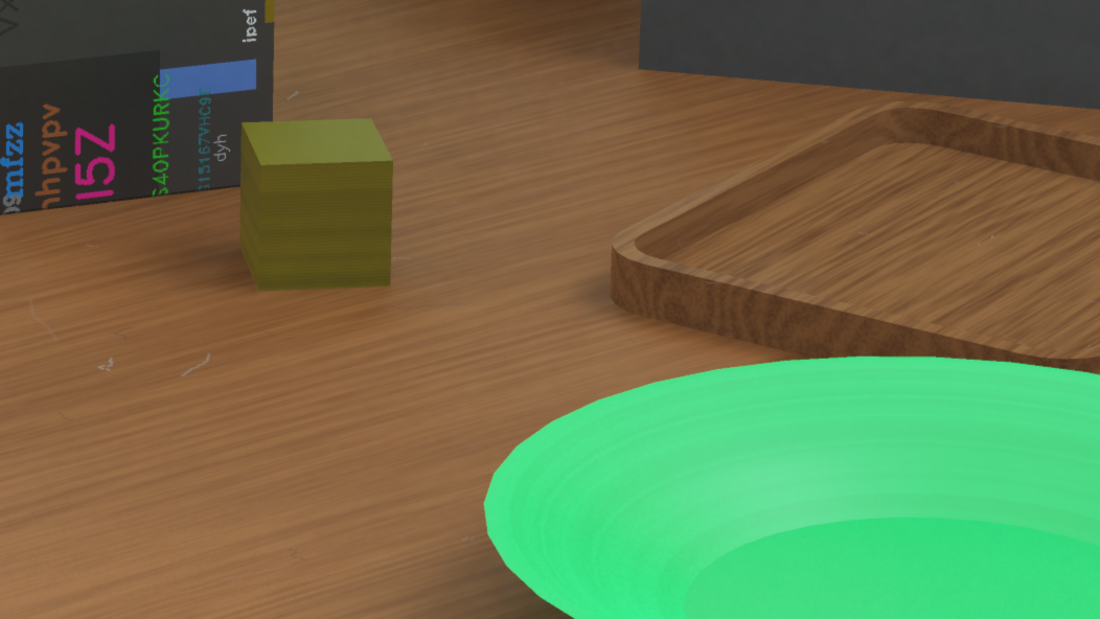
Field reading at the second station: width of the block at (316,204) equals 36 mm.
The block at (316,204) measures 36 mm across.
